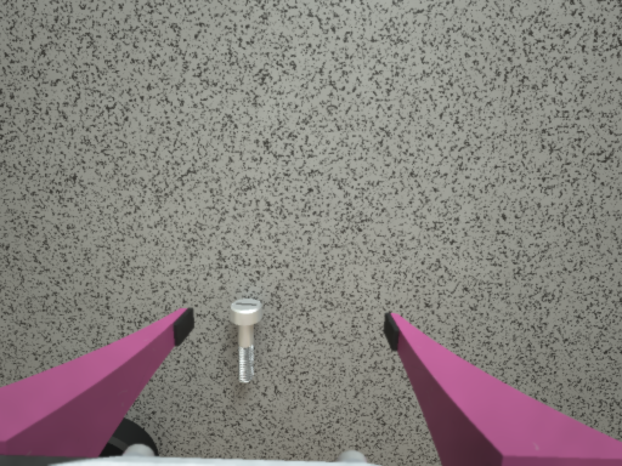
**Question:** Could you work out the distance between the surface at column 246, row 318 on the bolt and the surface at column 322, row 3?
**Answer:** About 8.5 inches.

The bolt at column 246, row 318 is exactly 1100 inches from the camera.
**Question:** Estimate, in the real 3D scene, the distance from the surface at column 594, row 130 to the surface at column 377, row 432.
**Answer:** About 11.2 inches.

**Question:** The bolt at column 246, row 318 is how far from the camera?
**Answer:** About 7.6 inches, going by the photo. Is 1100 inches a typo?

